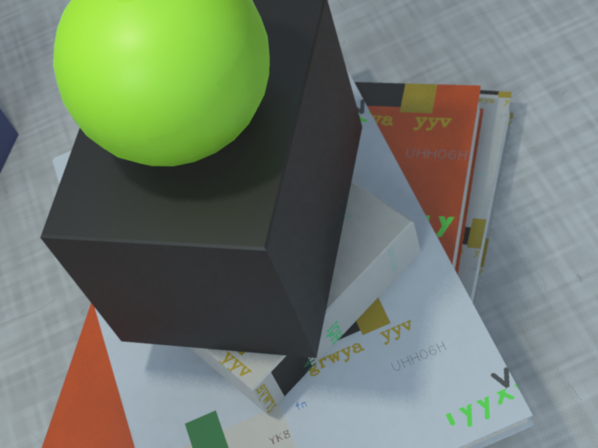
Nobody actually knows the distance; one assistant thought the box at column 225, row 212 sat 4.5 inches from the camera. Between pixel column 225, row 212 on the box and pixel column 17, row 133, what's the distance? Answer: 11 inches
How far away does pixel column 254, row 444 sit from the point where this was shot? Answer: Looks like 16.6 inches.
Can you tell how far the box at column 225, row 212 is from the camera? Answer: About 13.9 inches.
